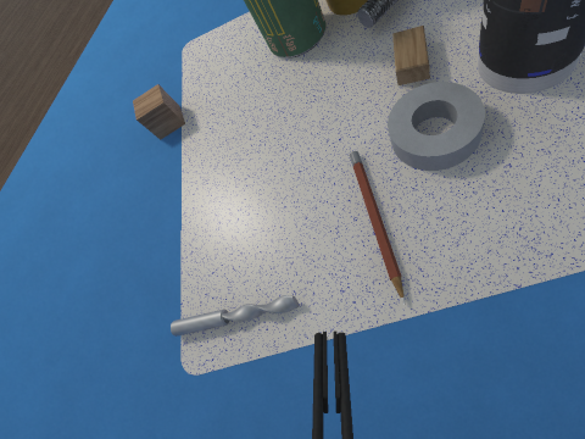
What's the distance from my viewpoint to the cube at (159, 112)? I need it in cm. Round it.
The range from the camera to the cube at (159, 112) is 36 centimeters.
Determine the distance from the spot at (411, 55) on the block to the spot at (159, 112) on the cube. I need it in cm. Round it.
From the spot at (411, 55) on the block to the spot at (159, 112) on the cube it is 25 centimeters.
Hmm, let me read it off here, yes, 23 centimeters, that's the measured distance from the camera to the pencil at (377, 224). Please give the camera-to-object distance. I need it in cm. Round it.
The distance between the lens and the pencil at (377, 224) is 23 centimeters.
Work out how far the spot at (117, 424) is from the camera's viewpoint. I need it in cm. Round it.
The range from the camera to the spot at (117, 424) is 26 centimeters.
